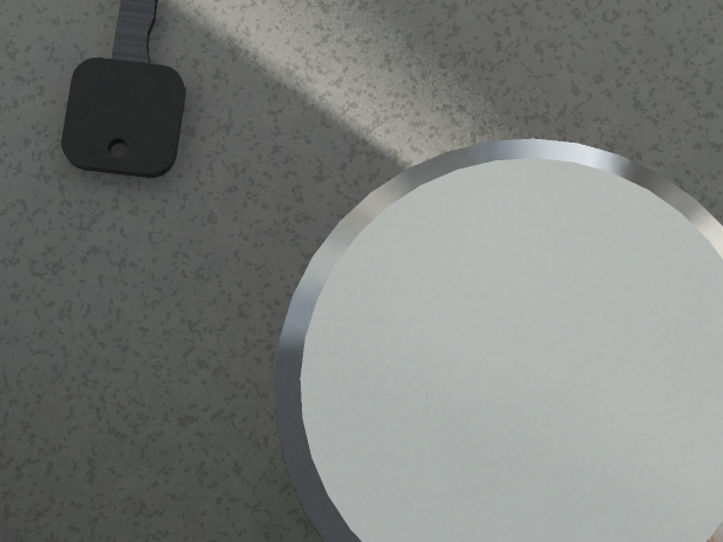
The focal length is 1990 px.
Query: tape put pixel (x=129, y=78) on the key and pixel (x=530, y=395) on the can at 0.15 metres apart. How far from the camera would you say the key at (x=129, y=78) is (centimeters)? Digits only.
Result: 39.8
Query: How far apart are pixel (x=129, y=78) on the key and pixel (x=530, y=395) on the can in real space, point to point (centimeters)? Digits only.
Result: 15
